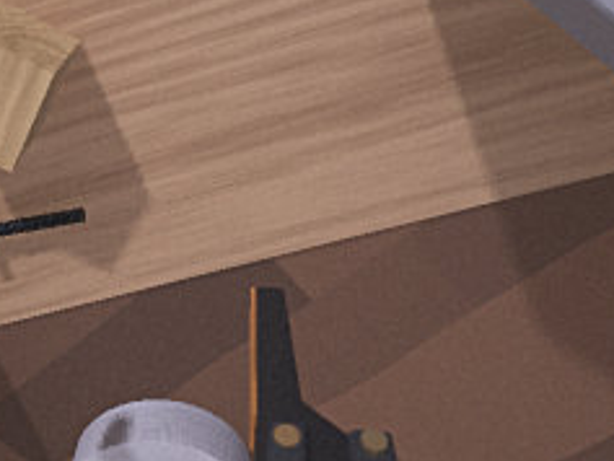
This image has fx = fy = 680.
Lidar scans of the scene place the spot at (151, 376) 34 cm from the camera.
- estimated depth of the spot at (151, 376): 34 cm
